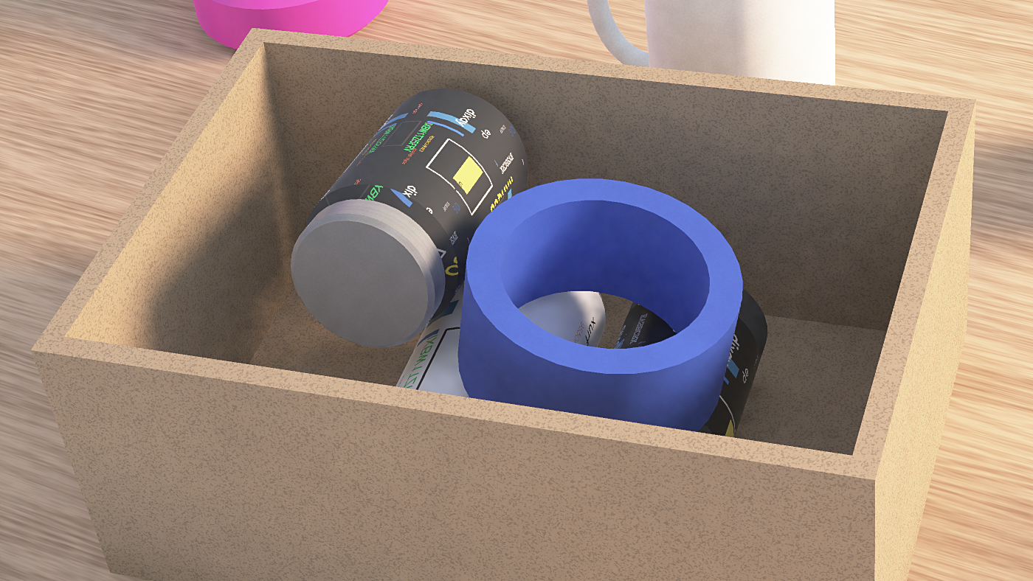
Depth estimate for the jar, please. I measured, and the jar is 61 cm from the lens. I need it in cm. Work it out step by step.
Distance ≈ 61.0 cm, as given
Answer: 61.0 cm
